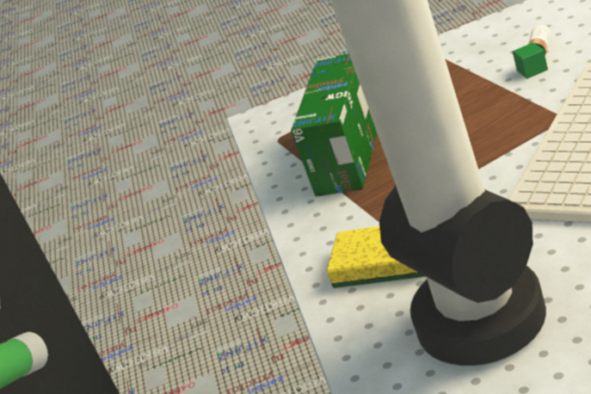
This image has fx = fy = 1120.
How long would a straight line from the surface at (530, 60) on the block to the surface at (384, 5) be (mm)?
602 mm
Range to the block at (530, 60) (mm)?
1406 mm
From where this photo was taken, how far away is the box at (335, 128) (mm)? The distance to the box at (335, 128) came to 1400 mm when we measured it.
1400 mm
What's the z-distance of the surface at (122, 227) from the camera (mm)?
3533 mm
